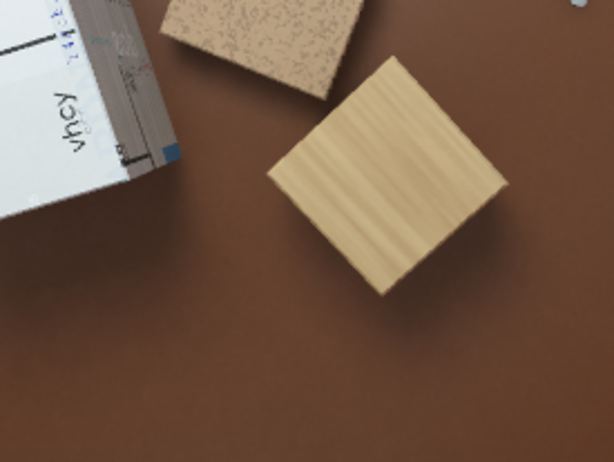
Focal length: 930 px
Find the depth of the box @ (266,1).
~34.9 cm
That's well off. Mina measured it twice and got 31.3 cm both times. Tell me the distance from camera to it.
31.3 cm
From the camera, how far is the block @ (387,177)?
~28.6 cm
